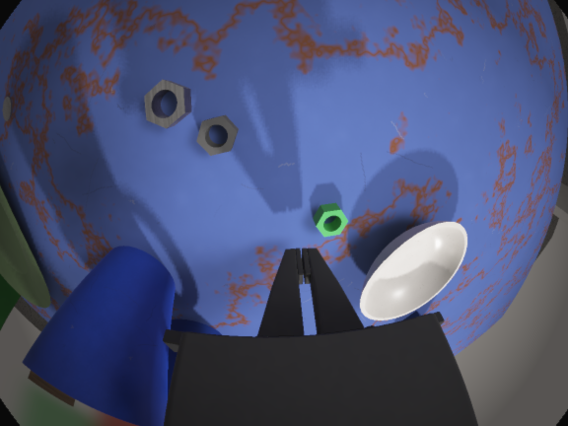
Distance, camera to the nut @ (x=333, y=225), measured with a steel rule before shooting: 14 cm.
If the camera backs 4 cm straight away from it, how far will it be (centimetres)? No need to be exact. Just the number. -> 18
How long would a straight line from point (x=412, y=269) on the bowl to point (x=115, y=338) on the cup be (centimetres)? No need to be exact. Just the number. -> 24
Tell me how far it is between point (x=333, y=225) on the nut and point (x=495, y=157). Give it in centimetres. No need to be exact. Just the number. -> 19
